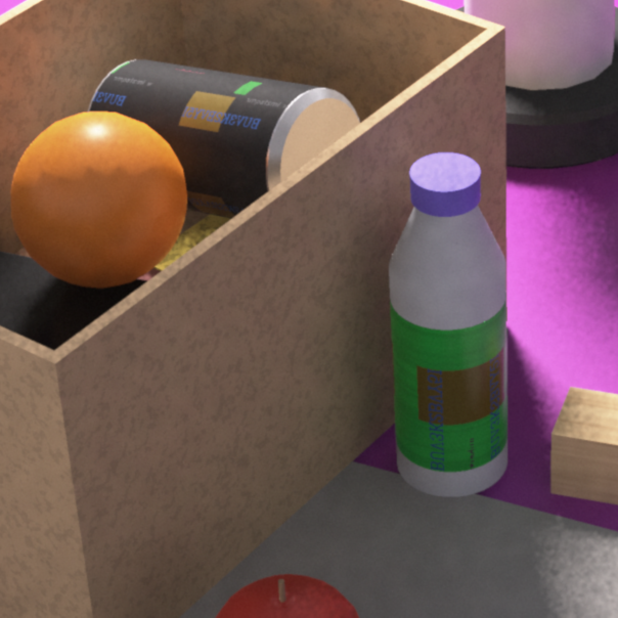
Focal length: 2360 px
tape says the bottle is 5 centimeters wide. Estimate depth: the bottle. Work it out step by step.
True size ≈ 5.0 cm (your figure)
Opposite edges: (391, 325), (506, 324)
Apparent size = sqrt((506 - 391)^2 + (325 - 324)^2) = 115 px
Depth = focal length * true size / apparent size = 2360 * 5.0 / 115 = 102.6 cm
